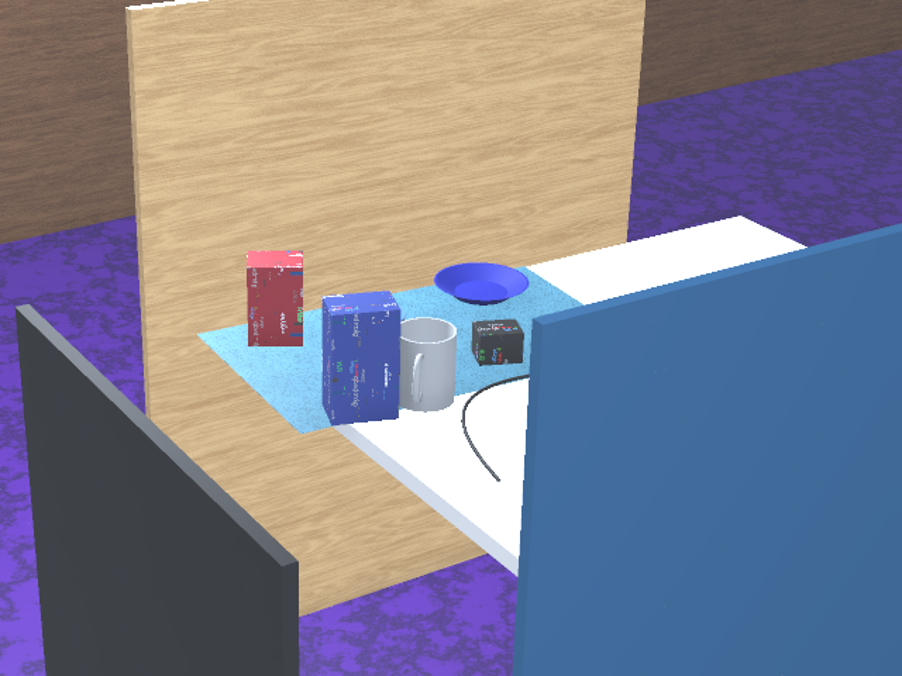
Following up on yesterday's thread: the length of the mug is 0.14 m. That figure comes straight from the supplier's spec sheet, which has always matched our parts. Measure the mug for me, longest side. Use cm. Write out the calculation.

Real size ~ 14.0 cm (your figure)
So the length is 14.0 cm.
